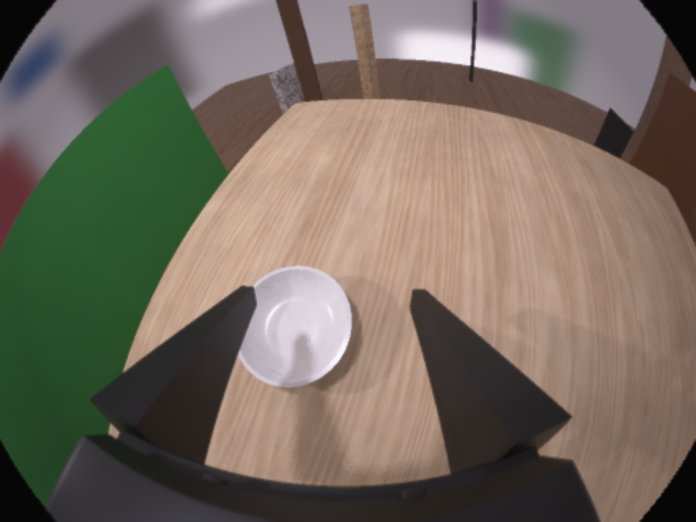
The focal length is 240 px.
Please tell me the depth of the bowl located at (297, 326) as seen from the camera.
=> 171 mm
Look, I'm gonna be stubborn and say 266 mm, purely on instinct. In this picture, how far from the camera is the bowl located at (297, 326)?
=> 171 mm
